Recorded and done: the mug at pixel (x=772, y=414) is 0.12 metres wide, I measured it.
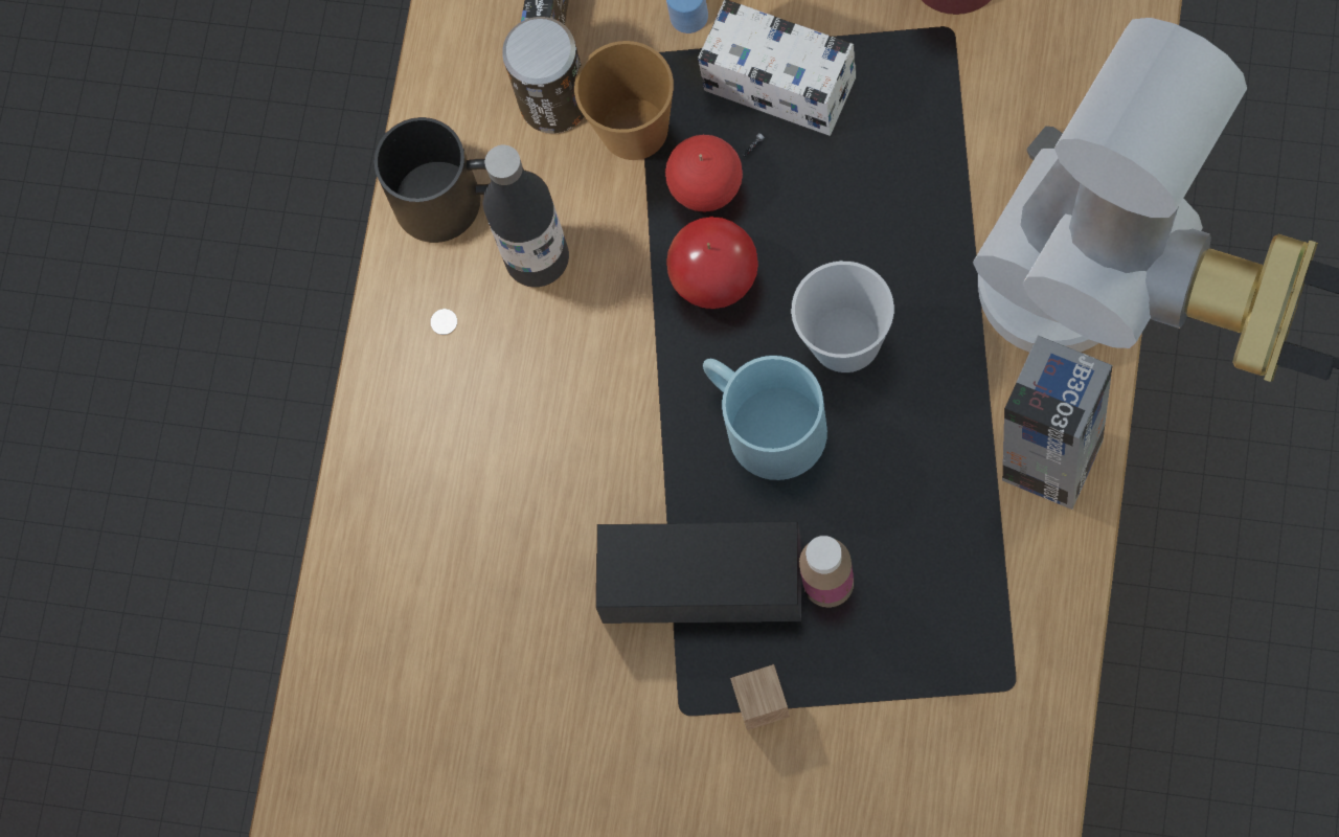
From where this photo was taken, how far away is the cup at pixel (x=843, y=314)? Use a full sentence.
The camera sees the cup at pixel (x=843, y=314) at a depth of 3.81 metres.
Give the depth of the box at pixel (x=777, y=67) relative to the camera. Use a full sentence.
The range from the camera to the box at pixel (x=777, y=67) is 3.81 metres.
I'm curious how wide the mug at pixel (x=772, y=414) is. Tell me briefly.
For the mug at pixel (x=772, y=414), the width is 0.12 metres.
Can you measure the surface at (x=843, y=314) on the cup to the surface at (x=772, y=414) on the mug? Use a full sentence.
Measured in 3D, the distance from the surface at (x=843, y=314) on the cup to the surface at (x=772, y=414) on the mug is 0.15 metres.
